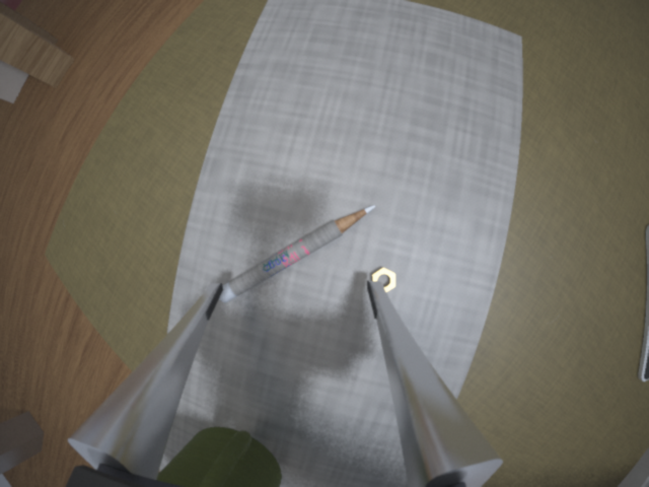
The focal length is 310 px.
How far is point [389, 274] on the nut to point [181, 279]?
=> 14.1 cm.
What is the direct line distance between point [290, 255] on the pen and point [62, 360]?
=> 173.4 cm.
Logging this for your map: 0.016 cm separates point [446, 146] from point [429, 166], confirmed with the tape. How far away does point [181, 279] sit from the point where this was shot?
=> 19.8 cm.
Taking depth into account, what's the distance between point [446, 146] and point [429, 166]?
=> It looks closer to 1.9 cm, so I'd double-check that 0.016 cm.
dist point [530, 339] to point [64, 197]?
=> 171 cm.
